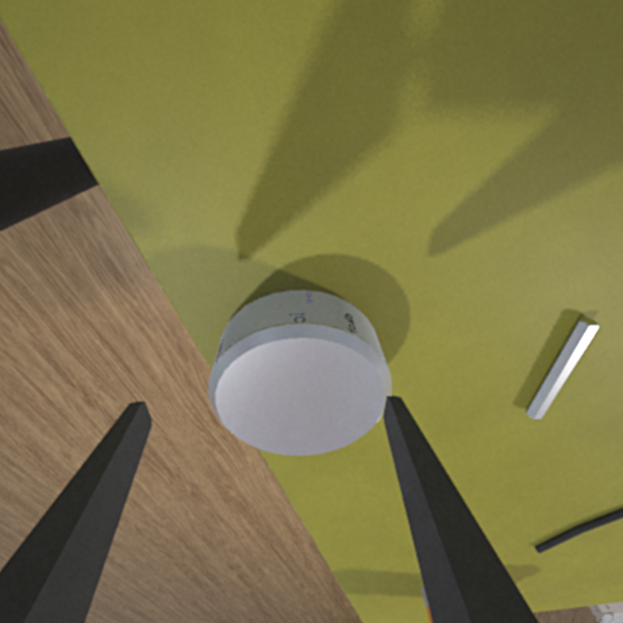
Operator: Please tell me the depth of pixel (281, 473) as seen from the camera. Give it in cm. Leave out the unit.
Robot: 24.7
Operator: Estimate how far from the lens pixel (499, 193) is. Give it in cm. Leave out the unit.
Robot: 14
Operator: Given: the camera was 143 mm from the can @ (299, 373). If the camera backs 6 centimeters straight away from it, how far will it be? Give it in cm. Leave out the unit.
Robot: 20.3
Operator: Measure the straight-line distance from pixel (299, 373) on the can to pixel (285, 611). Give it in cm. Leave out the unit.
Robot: 286.9
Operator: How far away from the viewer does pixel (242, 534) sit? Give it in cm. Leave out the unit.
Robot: 168.8
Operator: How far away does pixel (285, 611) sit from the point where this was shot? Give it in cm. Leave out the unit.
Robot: 228.9
